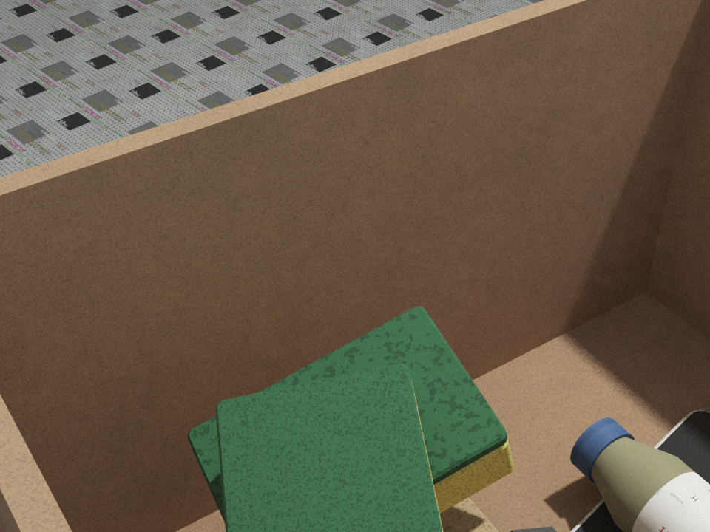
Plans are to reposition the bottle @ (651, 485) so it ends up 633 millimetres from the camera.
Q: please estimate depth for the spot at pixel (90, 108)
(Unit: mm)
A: Roughly 2068 millimetres
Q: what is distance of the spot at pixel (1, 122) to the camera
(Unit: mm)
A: Roughly 2035 millimetres
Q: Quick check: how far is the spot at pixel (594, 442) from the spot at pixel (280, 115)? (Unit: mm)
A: Roughly 221 millimetres
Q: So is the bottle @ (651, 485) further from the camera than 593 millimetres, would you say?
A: Nope
